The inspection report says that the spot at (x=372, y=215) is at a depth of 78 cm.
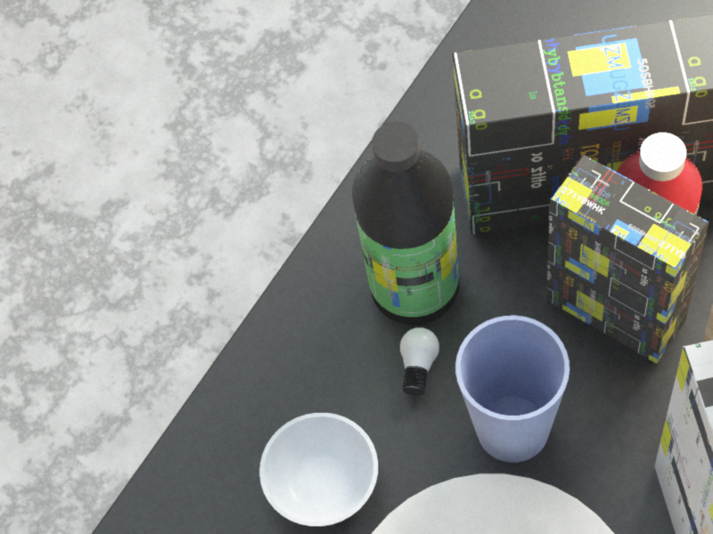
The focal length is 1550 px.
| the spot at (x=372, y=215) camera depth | 78 cm |
